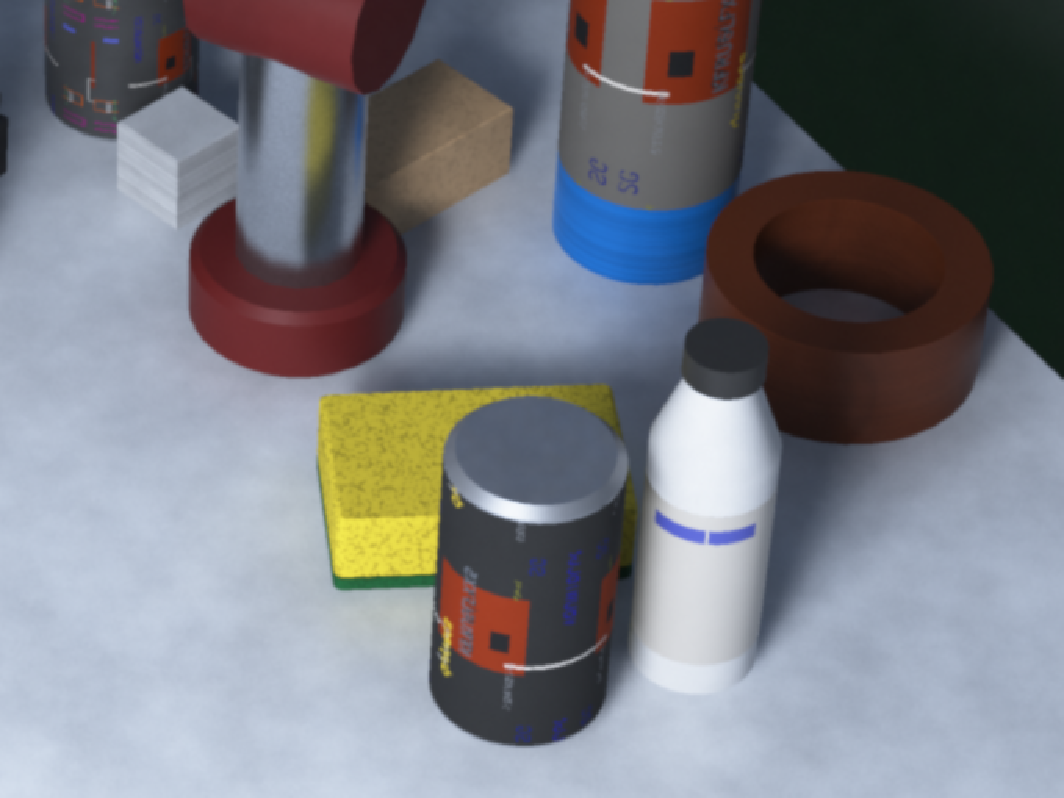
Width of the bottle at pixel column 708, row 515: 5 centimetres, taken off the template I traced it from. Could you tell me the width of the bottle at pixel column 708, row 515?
5 centimetres
